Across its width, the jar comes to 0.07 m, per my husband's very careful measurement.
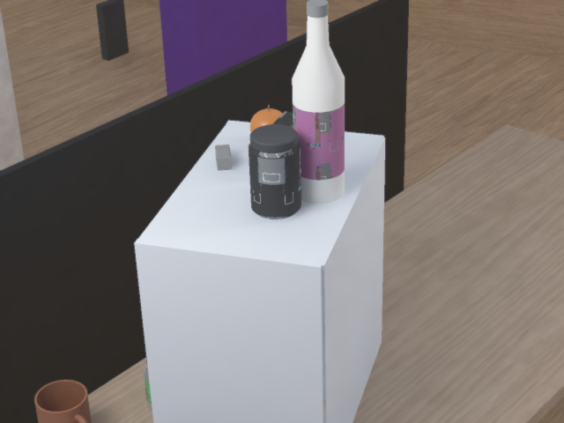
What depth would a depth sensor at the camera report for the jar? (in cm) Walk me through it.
True size ≈ 7.0 cm, as given
Edge pixels: (250, 172), (300, 171)
Size in the image = sqrt((300 - 250)^2 + (172 - 171)^2) = 50 px
Focal length ≈ 1140 px
Distance = focal length * true size / size in the image = 1140 * 7.0 / 50 = 159.6 cm
